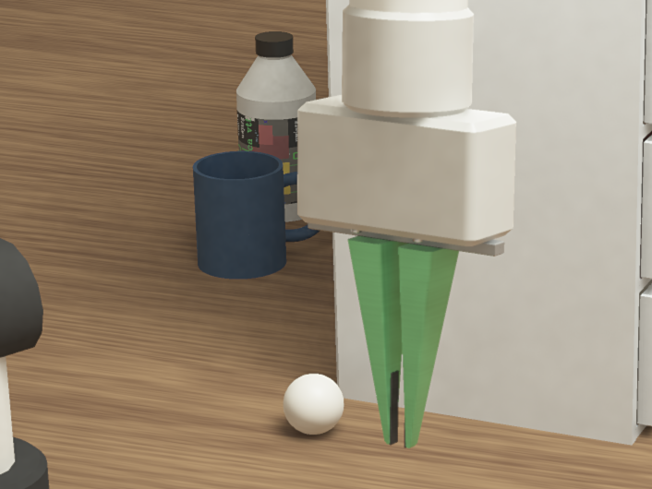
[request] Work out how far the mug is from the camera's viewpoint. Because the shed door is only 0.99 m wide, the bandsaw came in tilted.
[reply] ~1.89 m
